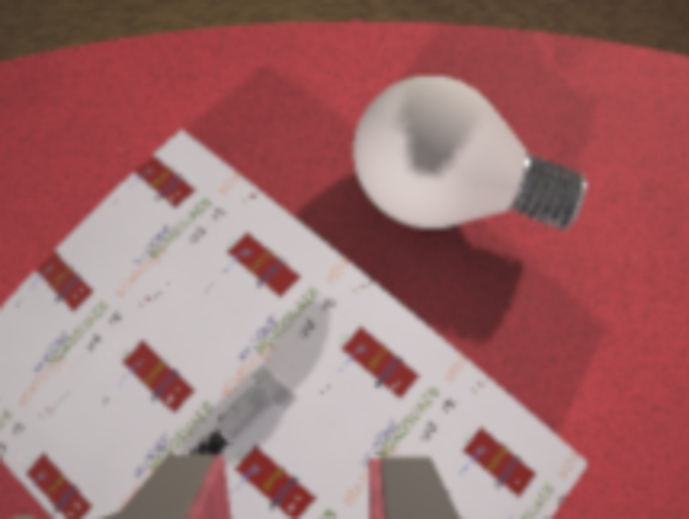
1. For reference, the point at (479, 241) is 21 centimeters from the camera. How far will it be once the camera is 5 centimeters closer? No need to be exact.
16 centimeters
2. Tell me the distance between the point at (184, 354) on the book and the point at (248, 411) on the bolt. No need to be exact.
3 centimeters
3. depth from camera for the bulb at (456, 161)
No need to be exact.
17 centimeters
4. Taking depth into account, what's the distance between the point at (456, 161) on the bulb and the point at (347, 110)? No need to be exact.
8 centimeters
